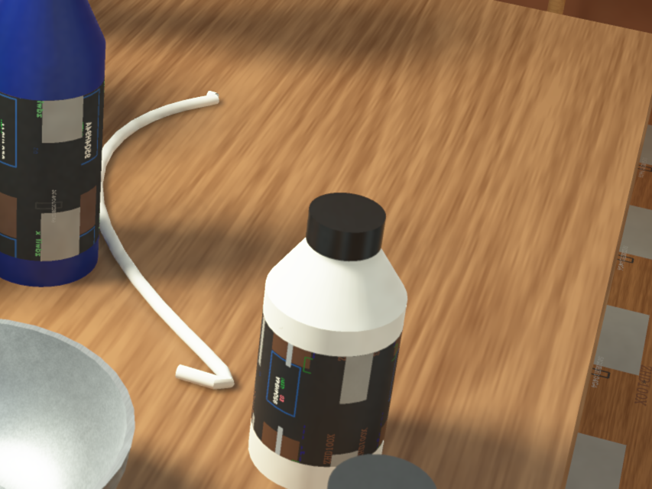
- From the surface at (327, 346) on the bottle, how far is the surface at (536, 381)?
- approximately 15.9 centimetres
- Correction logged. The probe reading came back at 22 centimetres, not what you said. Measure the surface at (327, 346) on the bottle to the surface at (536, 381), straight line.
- 22 centimetres
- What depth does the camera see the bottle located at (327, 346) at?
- approximately 79.2 centimetres
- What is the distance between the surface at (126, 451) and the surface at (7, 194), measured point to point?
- approximately 27.3 centimetres
